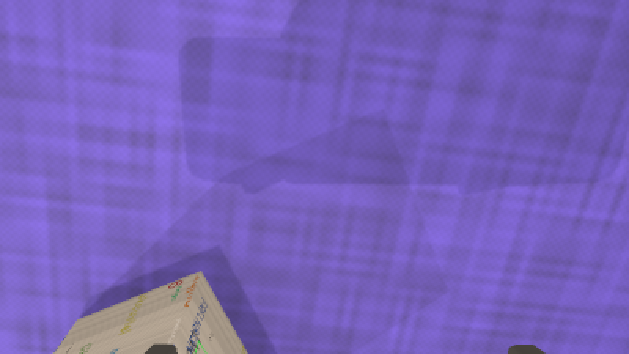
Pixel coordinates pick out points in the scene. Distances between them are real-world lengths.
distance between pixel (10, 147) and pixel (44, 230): 2.9cm
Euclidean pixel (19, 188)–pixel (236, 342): 8.8cm
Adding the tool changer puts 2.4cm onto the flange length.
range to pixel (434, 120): 14.7cm
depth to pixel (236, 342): 16.2cm
